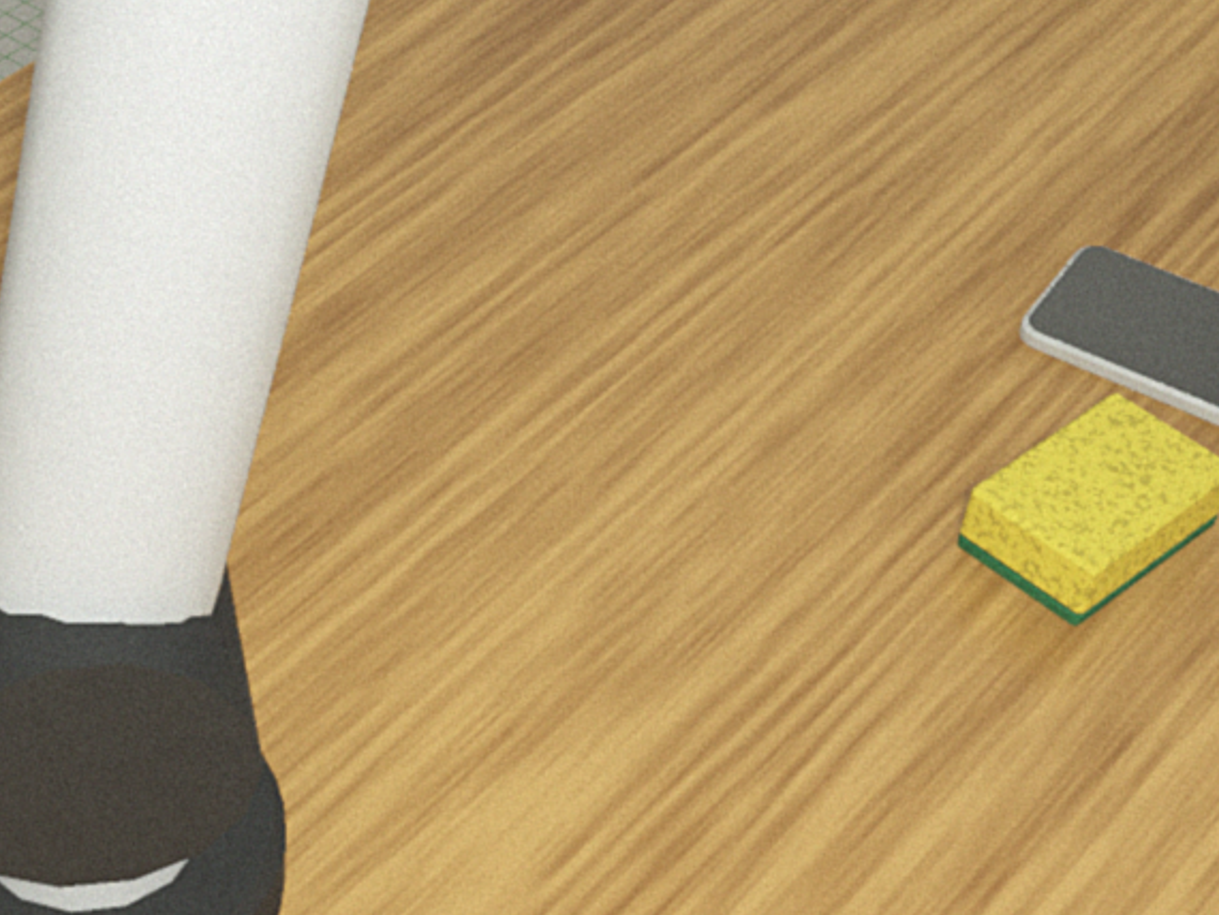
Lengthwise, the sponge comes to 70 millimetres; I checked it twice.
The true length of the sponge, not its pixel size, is 70 millimetres.
